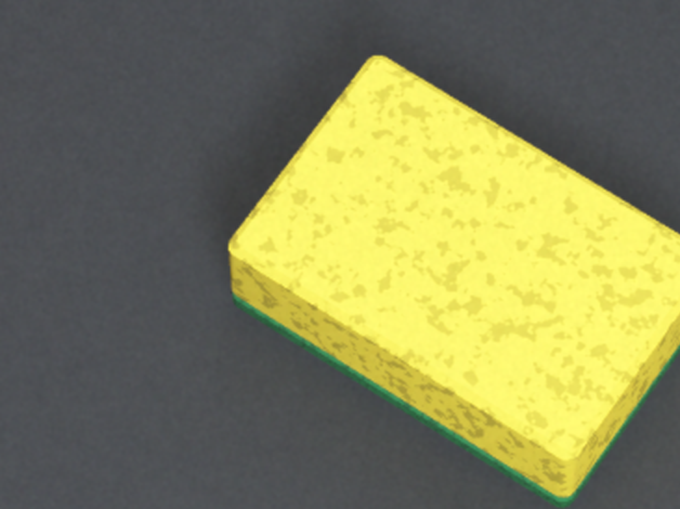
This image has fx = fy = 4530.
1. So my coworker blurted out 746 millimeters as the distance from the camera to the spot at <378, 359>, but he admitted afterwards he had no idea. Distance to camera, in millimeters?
about 1104 millimeters
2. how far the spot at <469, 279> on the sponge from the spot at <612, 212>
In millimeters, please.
about 39 millimeters
